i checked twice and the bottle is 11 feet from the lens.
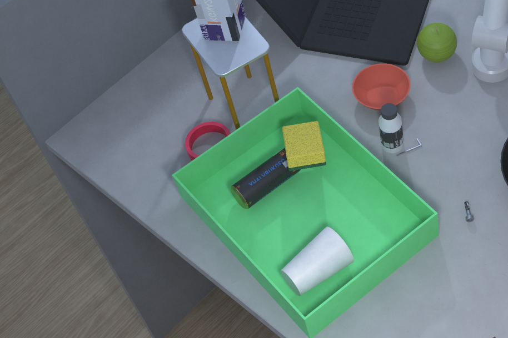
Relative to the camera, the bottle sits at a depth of 11 feet.
